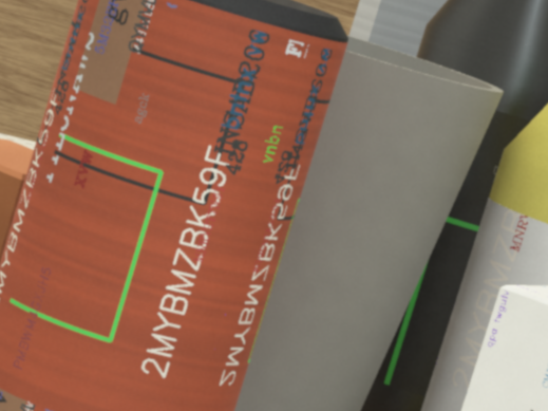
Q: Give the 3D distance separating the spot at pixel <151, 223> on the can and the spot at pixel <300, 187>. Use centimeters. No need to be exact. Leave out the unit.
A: 4
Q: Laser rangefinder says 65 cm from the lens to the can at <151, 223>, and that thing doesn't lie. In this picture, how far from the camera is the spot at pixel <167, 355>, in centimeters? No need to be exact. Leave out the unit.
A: 66
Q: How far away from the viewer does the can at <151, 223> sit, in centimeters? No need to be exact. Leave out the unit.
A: 65
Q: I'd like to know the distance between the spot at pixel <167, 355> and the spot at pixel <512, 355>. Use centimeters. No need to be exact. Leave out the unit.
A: 11
